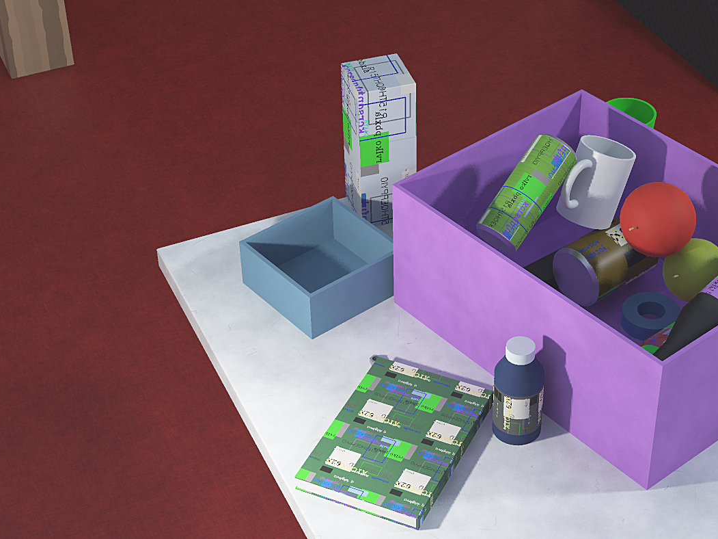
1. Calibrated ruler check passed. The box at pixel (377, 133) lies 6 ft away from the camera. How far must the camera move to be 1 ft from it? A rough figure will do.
5 ft.
